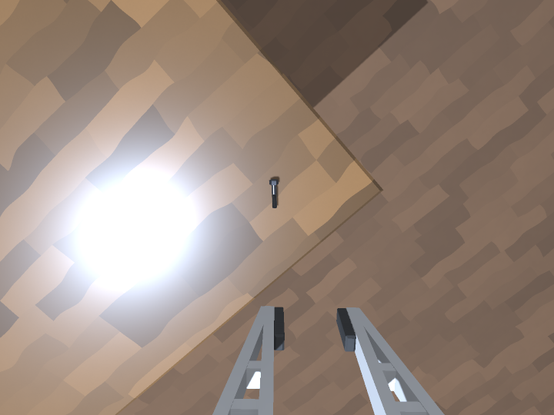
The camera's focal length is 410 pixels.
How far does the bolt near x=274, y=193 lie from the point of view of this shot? The camera sees the bolt near x=274, y=193 at a depth of 23.9 centimeters.
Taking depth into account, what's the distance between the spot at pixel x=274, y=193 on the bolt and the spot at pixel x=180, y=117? The segment joining the spot at pixel x=274, y=193 on the bolt and the spot at pixel x=180, y=117 has a length of 6.8 centimeters.
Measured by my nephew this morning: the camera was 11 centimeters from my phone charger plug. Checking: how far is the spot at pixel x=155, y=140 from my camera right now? The depth of the spot at pixel x=155, y=140 is 23.2 centimeters.
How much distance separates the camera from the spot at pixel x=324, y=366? The camera is separated from the spot at pixel x=324, y=366 by 110 centimeters.
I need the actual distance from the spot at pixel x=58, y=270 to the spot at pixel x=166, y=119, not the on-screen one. The Euclidean distance from the spot at pixel x=58, y=270 to the spot at pixel x=166, y=119 measures 11.6 centimeters.
